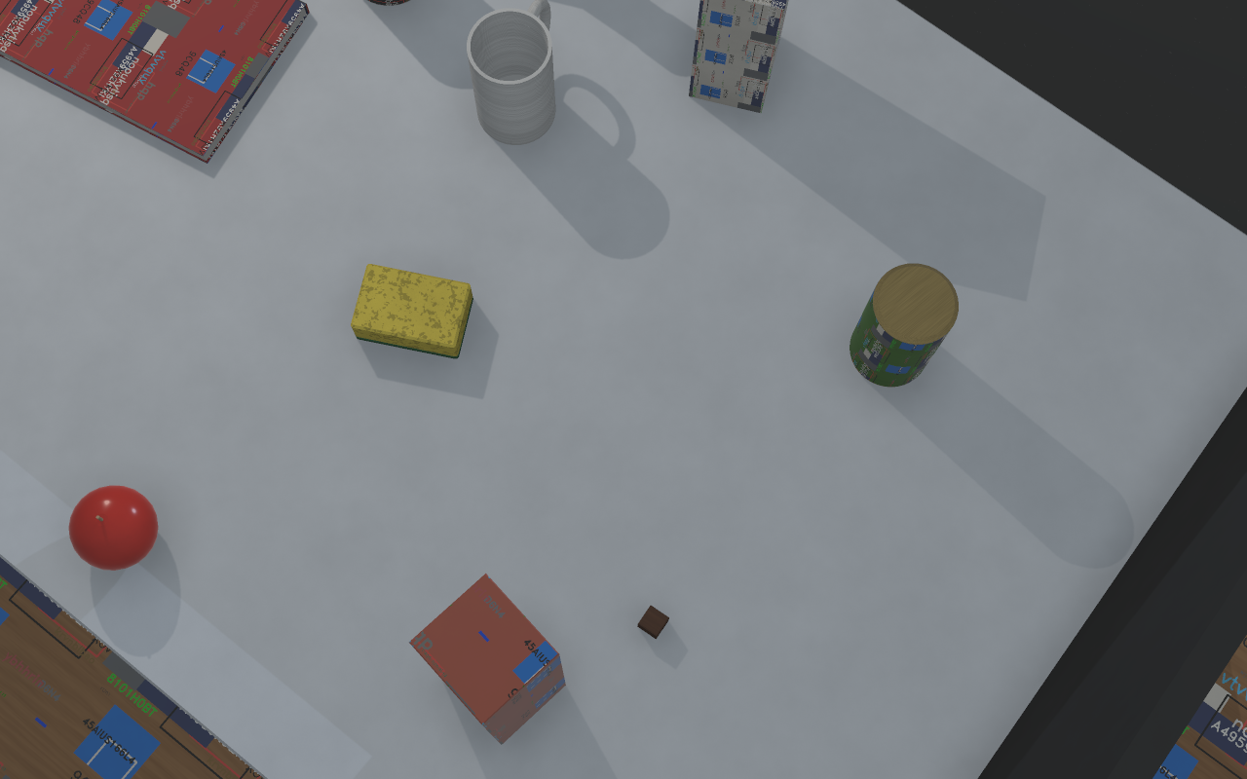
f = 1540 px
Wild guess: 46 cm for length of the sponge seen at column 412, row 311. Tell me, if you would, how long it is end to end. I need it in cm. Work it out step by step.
Depth ≈ 125.9 cm
Edges: (357, 300), (467, 322)
Size in pixels = sqrt((467 - 357)^2 + (322 - 300)^2) = 112 px
Actual size = depth * size in pixels / focal length = 125.9 * 112 / 1540 = 9.2 cm
